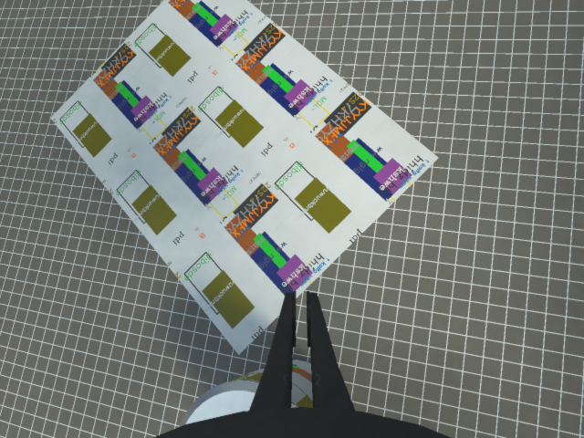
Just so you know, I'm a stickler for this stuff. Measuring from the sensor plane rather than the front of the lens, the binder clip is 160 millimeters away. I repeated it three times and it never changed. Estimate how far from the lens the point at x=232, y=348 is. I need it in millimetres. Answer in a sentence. The range from the camera to the point at x=232, y=348 is 331 millimeters.
